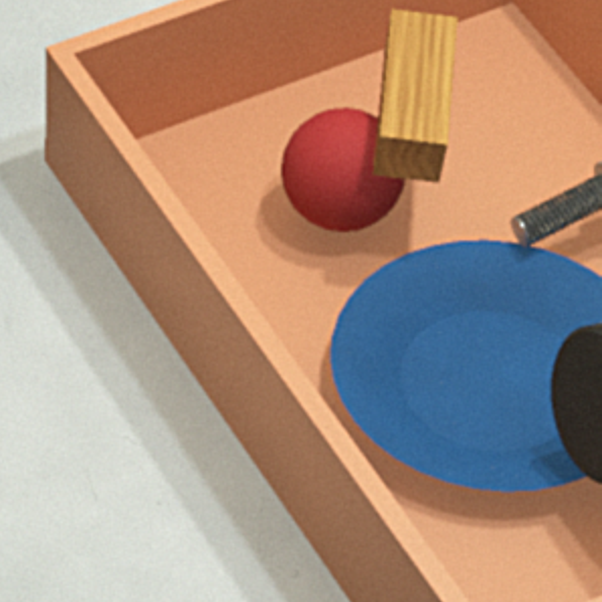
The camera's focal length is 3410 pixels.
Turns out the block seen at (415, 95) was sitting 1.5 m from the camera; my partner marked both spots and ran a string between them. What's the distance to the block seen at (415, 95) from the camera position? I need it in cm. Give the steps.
Depth ~ 150.0 cm (as stated)
No estimate is needed, so the answer is 150.0 cm.
